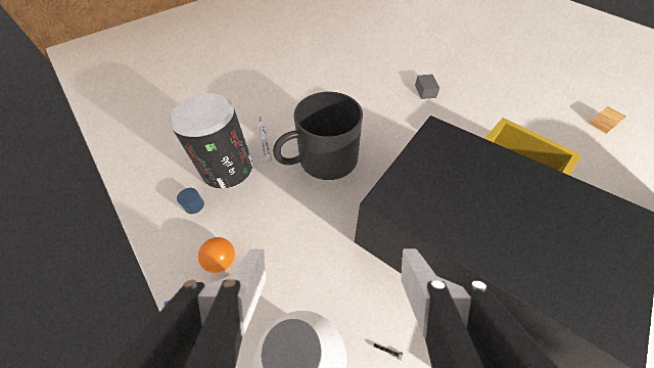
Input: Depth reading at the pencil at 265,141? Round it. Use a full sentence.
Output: In camera coordinates, the pencil at 265,141 has a depth of 0.45 m.
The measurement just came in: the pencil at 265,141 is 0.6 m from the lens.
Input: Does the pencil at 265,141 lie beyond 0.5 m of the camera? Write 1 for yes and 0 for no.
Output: 1
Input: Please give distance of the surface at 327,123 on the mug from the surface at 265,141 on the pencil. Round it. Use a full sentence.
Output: Going straight from the surface at 327,123 on the mug to the surface at 265,141 on the pencil covers 0.13 m.
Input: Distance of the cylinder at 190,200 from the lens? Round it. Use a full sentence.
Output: The depth of the cylinder at 190,200 is 0.5 m.
